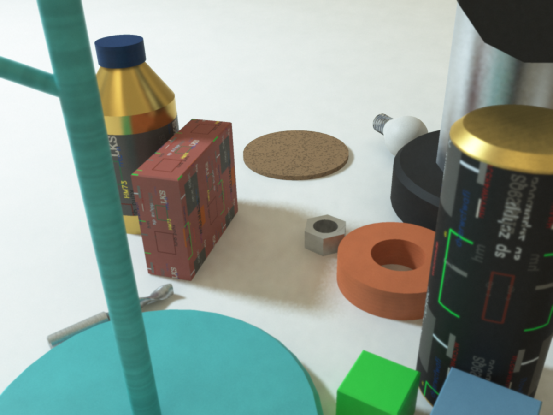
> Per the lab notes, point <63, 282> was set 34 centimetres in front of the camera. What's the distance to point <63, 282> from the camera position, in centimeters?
34 centimetres.
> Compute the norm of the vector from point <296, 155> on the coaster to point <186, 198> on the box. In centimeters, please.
17.4 centimetres.
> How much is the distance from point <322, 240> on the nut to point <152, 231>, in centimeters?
10.2 centimetres.
